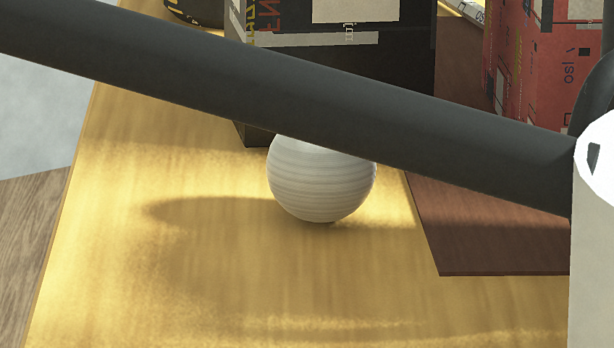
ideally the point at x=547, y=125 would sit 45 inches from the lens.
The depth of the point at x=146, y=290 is 30 inches.
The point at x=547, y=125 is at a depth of 34 inches.
